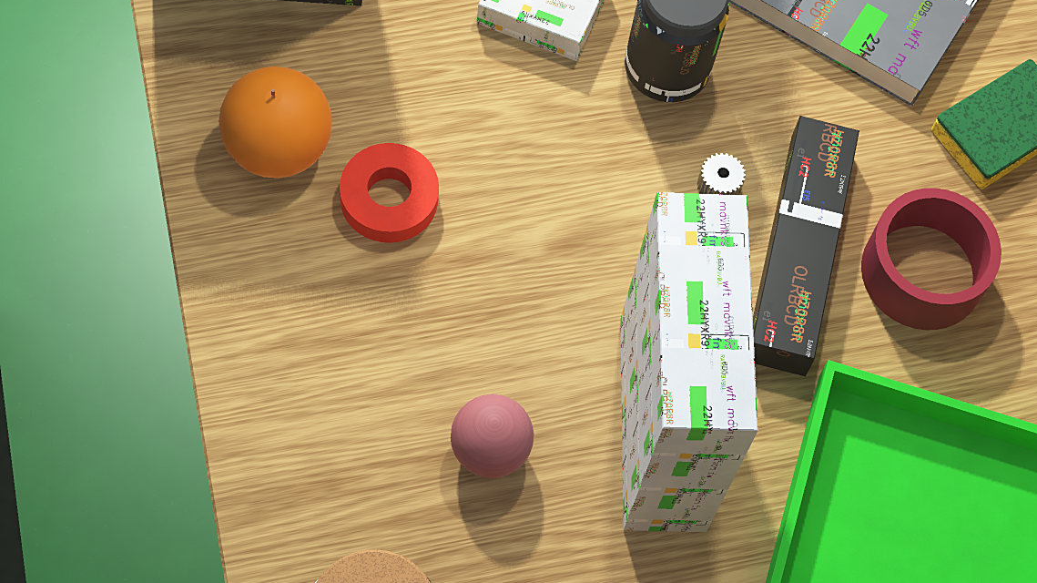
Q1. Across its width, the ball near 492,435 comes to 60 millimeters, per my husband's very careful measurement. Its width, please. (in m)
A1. 0.06 m

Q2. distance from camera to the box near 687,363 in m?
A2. 1.34 m

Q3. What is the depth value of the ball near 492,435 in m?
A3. 1.48 m

